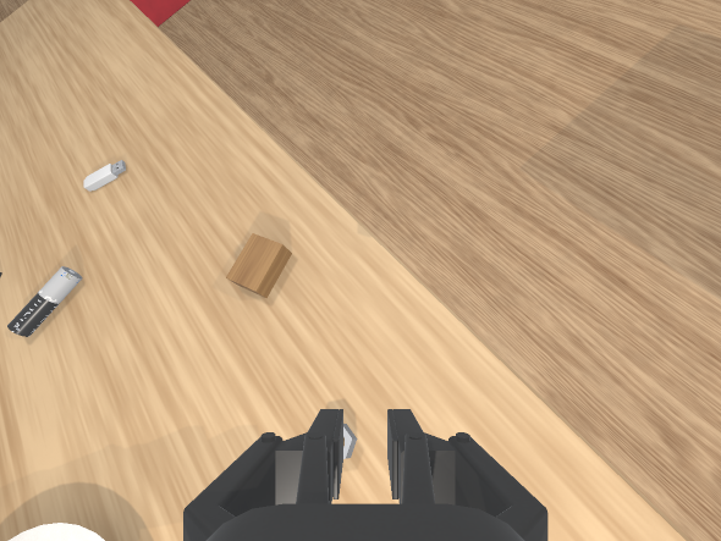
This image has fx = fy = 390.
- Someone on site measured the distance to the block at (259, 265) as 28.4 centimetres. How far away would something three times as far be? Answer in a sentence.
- That comes to 85.2 centimetres.
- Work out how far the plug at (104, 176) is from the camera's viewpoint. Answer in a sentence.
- The depth is 39.3 centimetres.
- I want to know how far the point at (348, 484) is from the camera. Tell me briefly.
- 22.4 centimetres.
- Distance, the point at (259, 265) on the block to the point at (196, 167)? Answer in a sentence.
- It comes to 15.3 centimetres.
